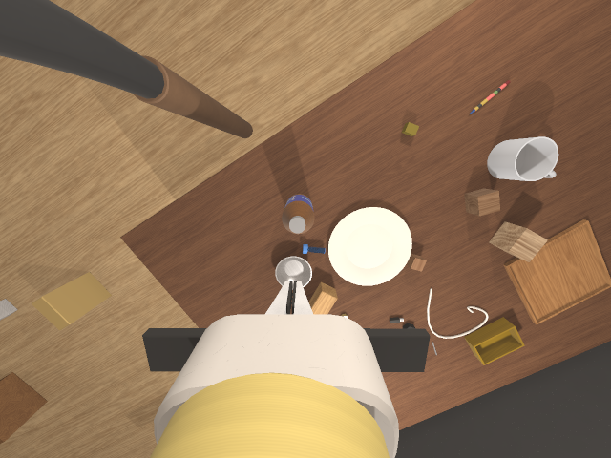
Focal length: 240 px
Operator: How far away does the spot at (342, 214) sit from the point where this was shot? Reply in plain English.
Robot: In camera coordinates, the spot at (342, 214) has a depth of 611 millimetres.
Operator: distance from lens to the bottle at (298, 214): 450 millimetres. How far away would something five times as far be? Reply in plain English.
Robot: It works out to 2250 millimetres.
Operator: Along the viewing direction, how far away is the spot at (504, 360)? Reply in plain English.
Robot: The depth of the spot at (504, 360) is 738 millimetres.
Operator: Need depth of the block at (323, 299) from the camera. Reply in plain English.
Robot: The block at (323, 299) has a depth from the camera of 619 millimetres.
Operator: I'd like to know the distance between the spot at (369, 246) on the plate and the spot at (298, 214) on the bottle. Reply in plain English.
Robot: Taking depth into account, the spot at (369, 246) on the plate and the spot at (298, 214) on the bottle are 266 millimetres apart.
